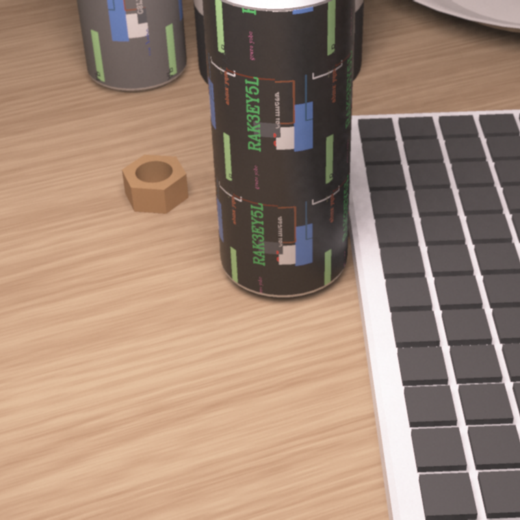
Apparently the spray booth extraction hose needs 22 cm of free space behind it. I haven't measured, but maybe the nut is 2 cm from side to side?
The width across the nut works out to 3 cm.
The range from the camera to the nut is 47 cm.
